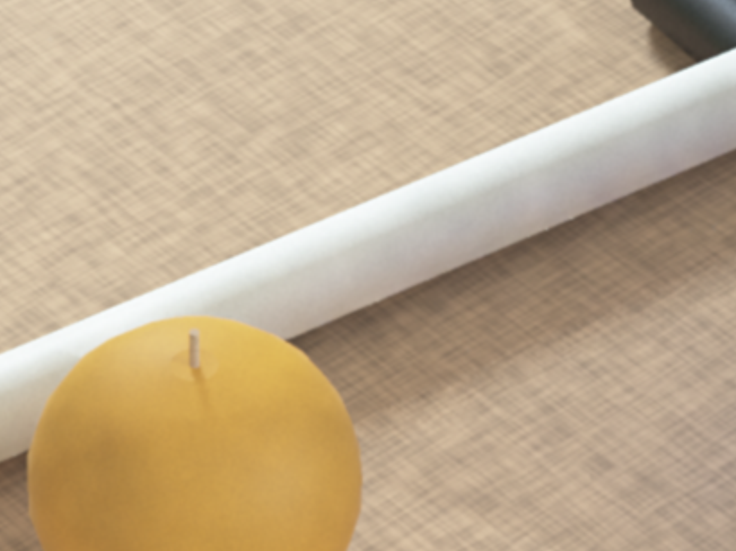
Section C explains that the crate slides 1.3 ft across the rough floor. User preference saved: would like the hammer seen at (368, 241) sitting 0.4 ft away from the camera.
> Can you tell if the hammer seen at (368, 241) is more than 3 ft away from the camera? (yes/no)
yes
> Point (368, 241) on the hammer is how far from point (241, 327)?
0.3 ft
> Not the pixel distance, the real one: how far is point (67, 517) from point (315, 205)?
0.6 ft
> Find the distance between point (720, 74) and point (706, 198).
0.1 ft
